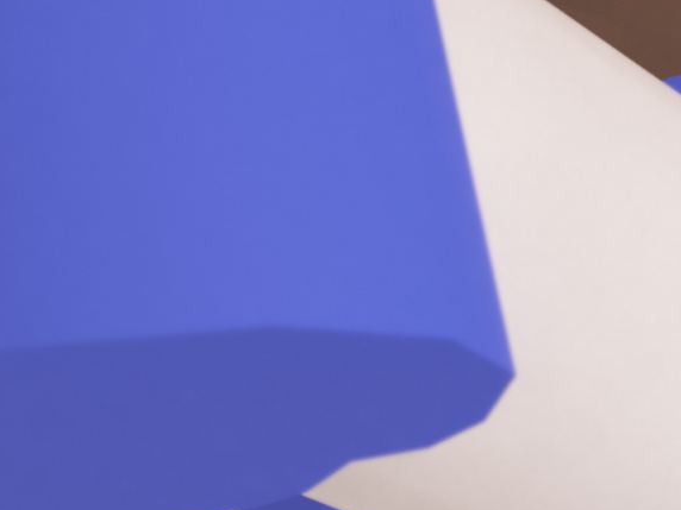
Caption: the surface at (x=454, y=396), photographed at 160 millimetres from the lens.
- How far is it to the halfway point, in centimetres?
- 8 cm
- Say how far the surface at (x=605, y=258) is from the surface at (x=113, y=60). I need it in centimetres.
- 7.3 cm
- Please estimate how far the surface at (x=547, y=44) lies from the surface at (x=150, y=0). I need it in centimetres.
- 6.6 cm
